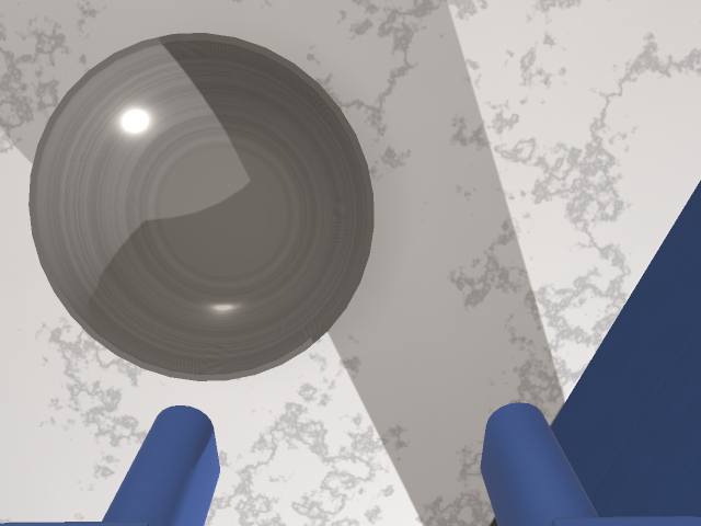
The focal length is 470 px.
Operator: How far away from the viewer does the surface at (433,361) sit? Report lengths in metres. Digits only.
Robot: 0.252
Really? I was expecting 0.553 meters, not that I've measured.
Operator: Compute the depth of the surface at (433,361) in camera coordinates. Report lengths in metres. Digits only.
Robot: 0.252
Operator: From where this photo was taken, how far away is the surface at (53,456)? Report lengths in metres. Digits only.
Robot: 0.261
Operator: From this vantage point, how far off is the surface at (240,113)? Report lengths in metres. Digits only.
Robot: 0.227
